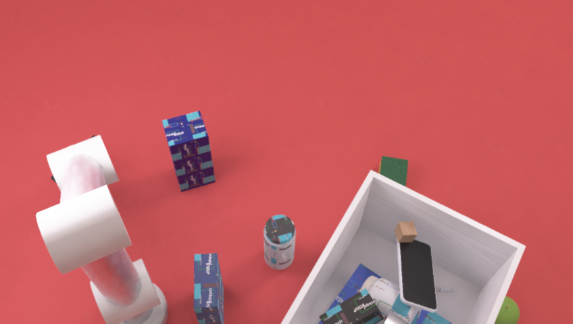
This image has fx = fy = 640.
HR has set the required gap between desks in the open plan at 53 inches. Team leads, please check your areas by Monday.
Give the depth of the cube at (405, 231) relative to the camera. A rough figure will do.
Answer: 46 inches
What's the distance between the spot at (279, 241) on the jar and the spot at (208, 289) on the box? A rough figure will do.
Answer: 6 inches
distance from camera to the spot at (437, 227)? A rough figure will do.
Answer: 47 inches
